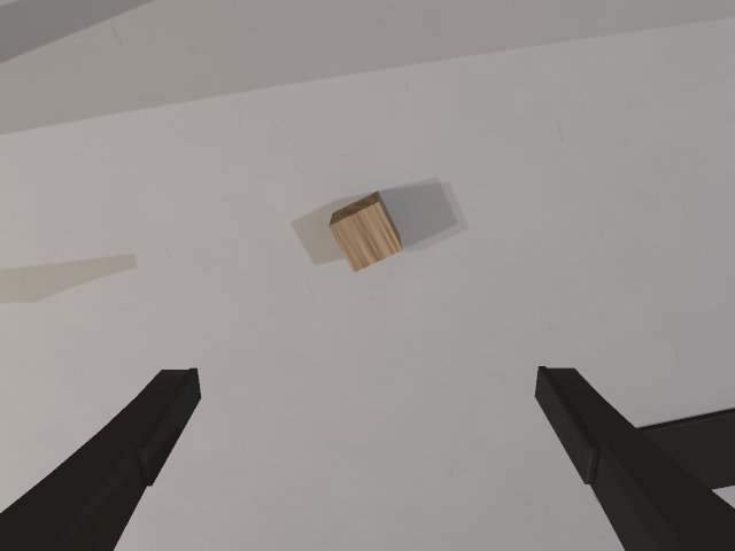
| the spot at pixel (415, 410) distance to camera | 419 millimetres |
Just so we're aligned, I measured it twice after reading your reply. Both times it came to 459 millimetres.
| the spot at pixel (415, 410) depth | 459 millimetres |
